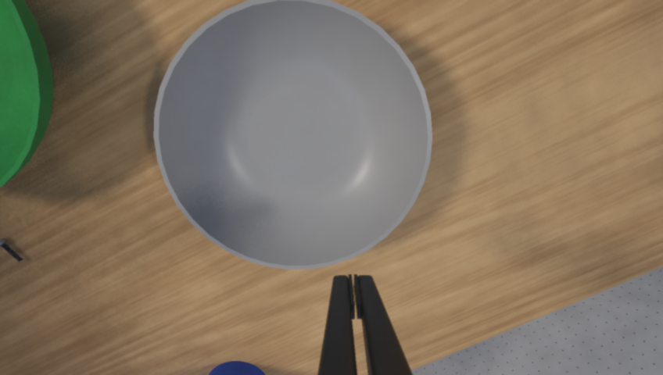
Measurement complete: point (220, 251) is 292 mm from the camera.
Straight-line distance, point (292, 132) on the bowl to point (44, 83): 149 mm.
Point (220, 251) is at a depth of 292 mm.
